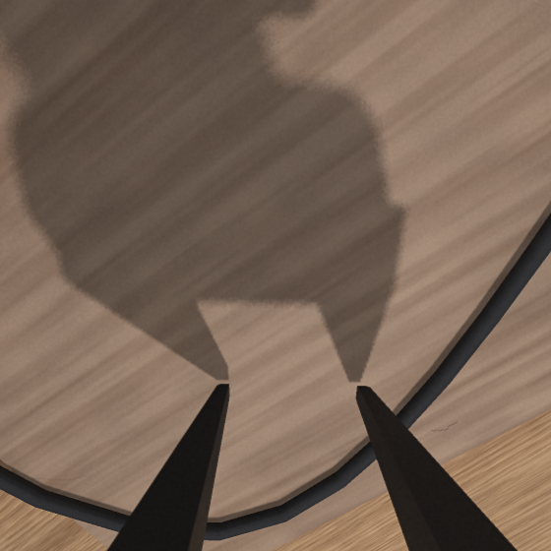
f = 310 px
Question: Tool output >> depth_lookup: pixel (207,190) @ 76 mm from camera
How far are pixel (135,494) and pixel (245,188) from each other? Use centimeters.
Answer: 10.7 cm

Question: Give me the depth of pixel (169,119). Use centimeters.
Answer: 7.1 cm

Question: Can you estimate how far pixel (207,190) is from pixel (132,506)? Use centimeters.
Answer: 10.9 cm

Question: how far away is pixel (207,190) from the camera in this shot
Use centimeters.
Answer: 7.6 cm

